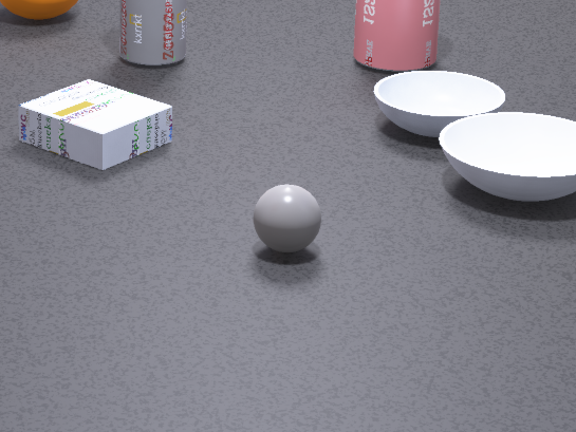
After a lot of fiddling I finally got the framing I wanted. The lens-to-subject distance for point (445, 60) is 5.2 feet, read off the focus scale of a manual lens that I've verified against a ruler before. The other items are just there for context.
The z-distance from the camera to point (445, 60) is 5.2 feet.
